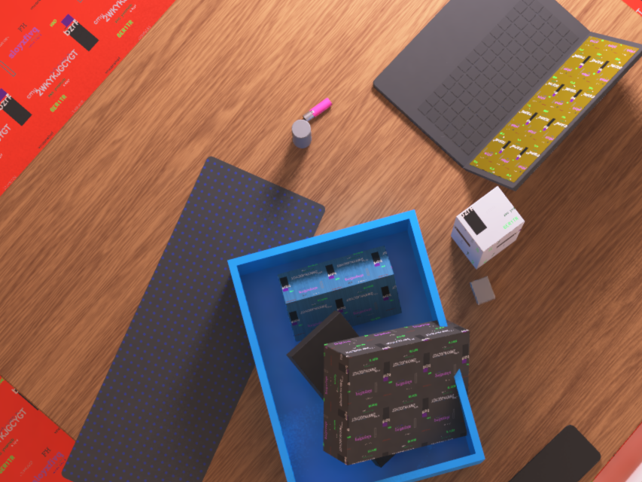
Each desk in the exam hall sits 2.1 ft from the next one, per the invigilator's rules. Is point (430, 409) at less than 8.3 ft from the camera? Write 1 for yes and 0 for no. 0
